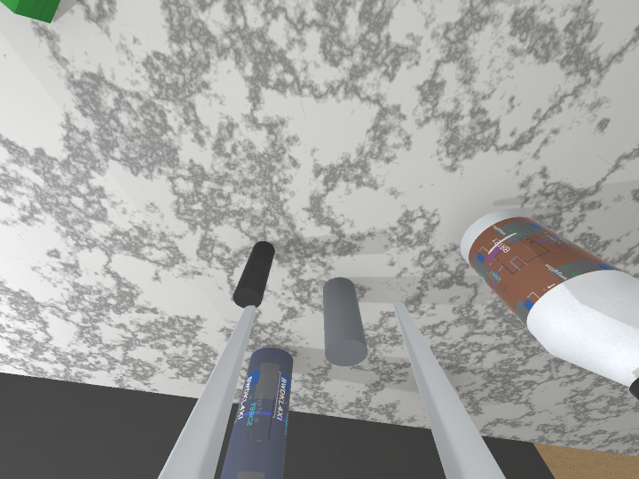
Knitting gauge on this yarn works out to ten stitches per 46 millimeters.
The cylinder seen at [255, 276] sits 179 millimeters from the camera.
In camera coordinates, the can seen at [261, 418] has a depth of 227 millimeters.
